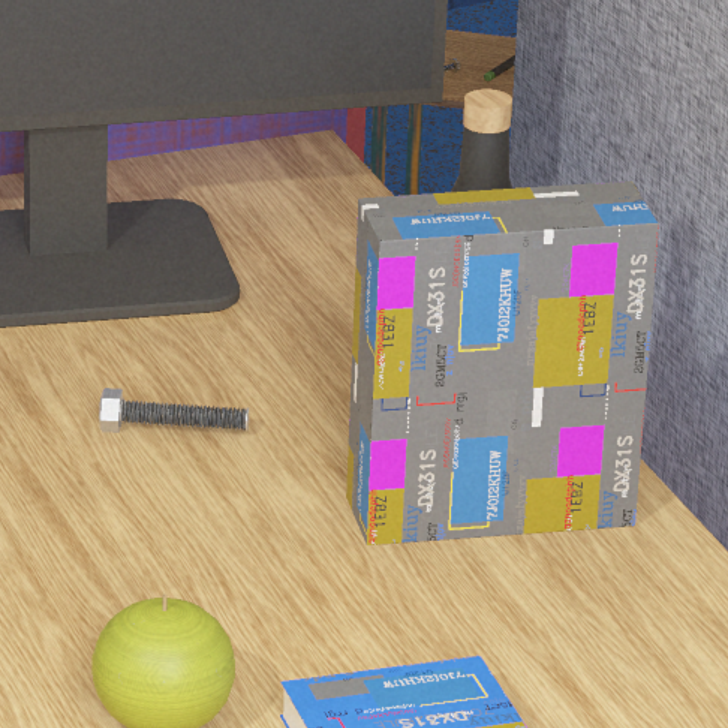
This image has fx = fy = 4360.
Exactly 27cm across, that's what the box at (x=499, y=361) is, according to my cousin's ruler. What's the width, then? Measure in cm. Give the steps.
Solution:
Physical size = 27.0 cm, as given
There's nothing to calculate: the width is 27.0 cm.
